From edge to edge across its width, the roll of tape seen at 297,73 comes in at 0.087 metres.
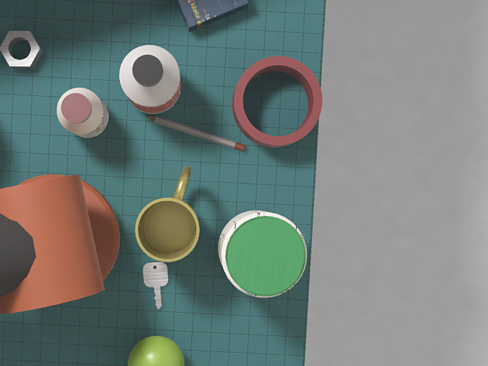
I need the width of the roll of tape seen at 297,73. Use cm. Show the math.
Real size ≈ 8.7 cm (your figure)
No estimate is needed, so the answer is 8.7 cm.
